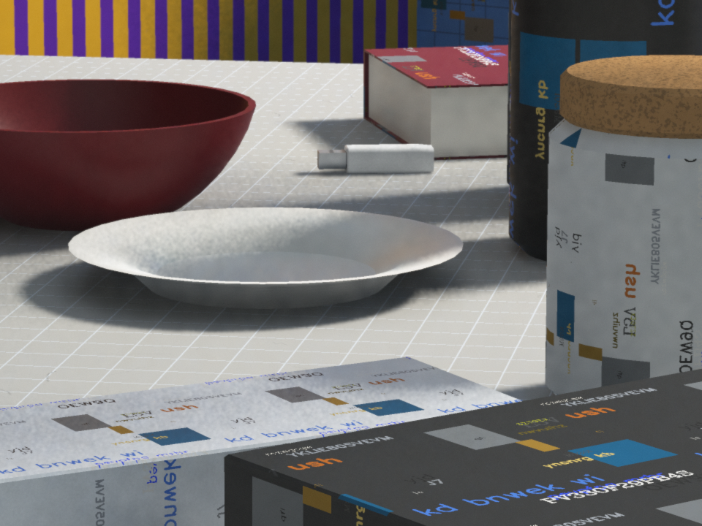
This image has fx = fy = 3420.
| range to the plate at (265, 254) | 127 cm |
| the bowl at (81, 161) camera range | 129.6 cm |
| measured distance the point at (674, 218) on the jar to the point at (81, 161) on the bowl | 34.8 cm |
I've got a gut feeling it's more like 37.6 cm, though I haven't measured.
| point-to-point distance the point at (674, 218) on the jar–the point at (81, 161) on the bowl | 34.8 cm |
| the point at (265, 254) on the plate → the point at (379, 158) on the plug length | 19.9 cm |
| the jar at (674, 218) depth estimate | 101.1 cm |
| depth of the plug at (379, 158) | 146 cm |
